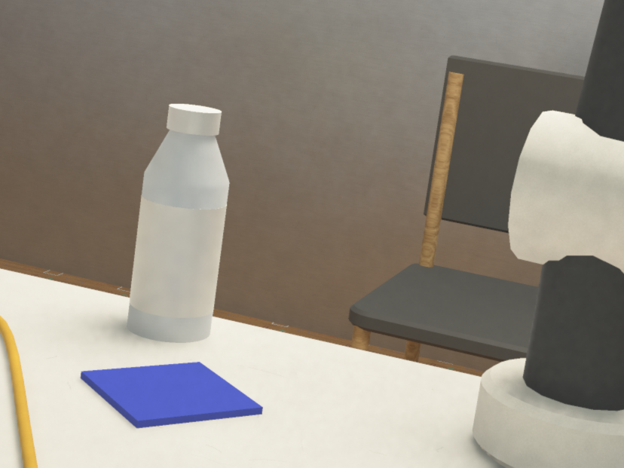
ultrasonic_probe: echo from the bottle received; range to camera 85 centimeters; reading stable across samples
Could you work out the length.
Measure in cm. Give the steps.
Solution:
Depth = 85.0 cm, as given
Endpoints: (166, 342), (195, 105)
Size in the image = sqrt((195 - 166)^2 + (342 - 105)^2) = 239 px
Focal length: about 1190 px
True size = depth * size in the image / focal length = 85.0 * 239 / 1190 = 17.1 cm
